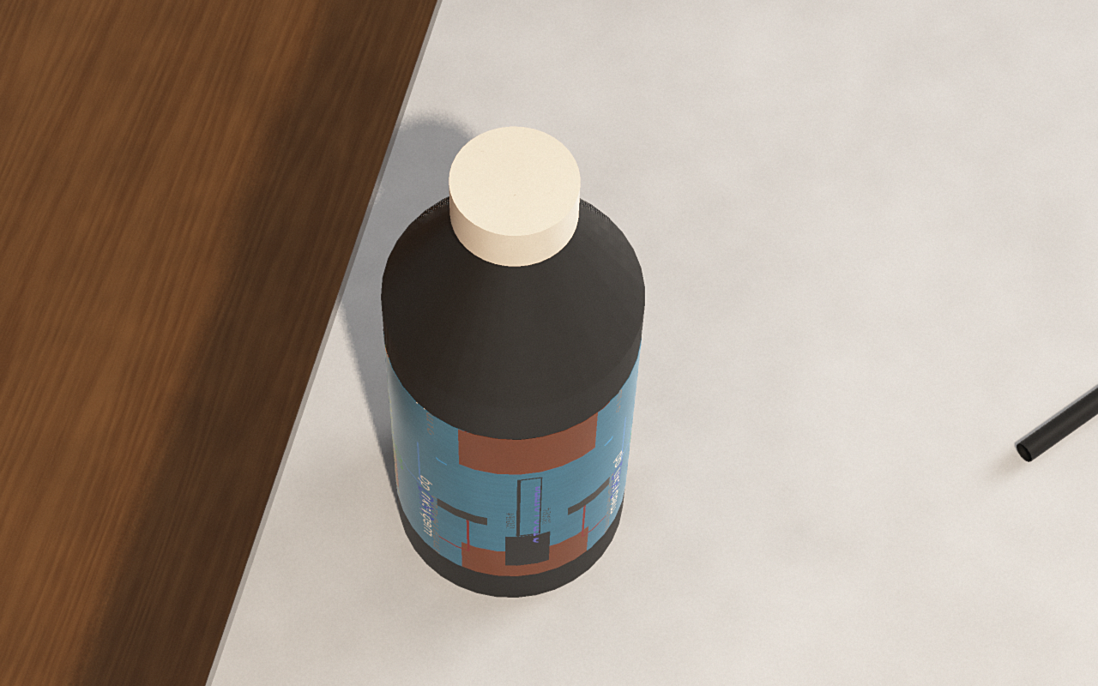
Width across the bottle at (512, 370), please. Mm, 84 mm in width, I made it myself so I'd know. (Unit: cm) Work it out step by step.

Actual span = 8.4 cm, as given
Answer: 8.4 cm
